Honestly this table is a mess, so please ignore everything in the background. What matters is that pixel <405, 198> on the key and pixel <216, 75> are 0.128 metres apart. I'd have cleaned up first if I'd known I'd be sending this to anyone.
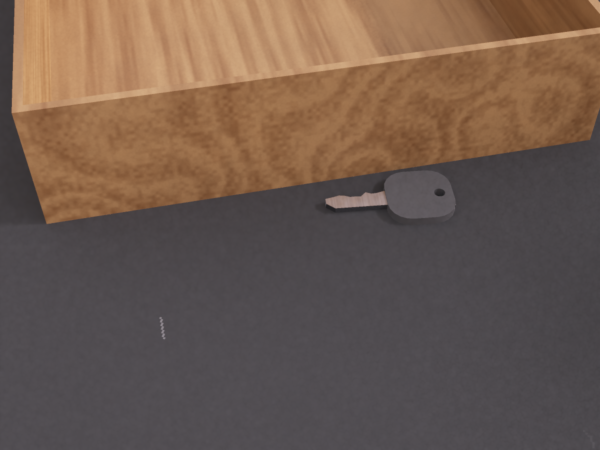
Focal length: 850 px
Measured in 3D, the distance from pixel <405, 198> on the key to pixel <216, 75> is 0.128 metres.
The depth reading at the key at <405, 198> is 0.373 metres.
